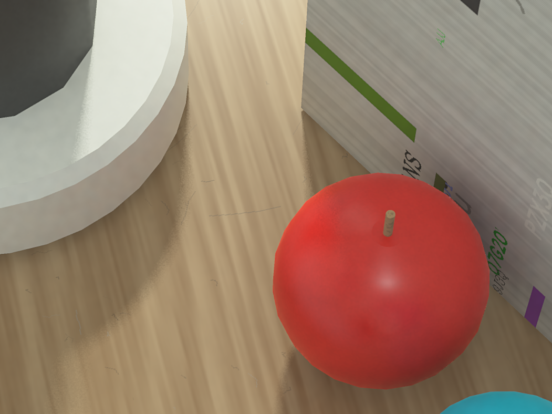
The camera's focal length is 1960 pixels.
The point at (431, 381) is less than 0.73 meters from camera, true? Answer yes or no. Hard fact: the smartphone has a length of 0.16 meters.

Yes

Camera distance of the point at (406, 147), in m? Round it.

About 0.57 meters from the camera.

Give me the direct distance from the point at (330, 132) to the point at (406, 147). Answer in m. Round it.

approx 0.04 meters

